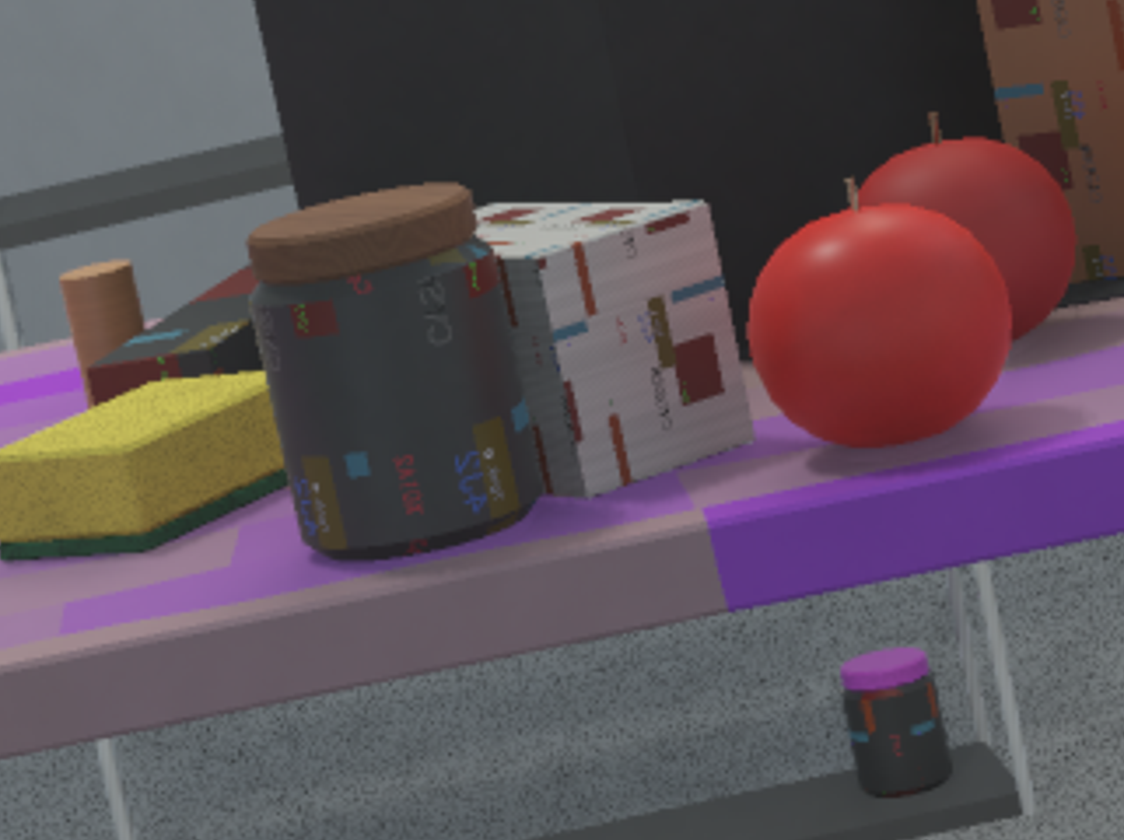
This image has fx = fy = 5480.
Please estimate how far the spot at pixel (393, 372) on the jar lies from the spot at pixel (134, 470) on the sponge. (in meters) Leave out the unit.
0.14
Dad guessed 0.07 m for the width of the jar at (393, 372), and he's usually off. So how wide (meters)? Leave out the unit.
0.08
